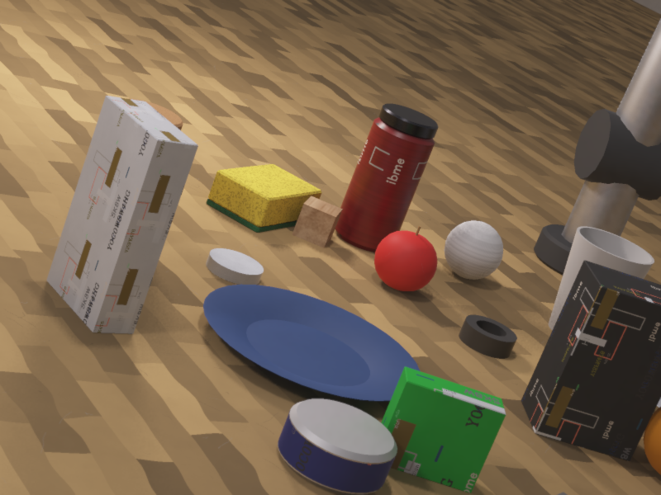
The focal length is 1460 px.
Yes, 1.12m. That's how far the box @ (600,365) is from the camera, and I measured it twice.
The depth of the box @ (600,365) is 1.12m.
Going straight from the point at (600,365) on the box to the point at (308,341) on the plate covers 0.23m.
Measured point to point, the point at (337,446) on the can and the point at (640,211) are 1.15m apart.
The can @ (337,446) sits 0.92m from the camera.
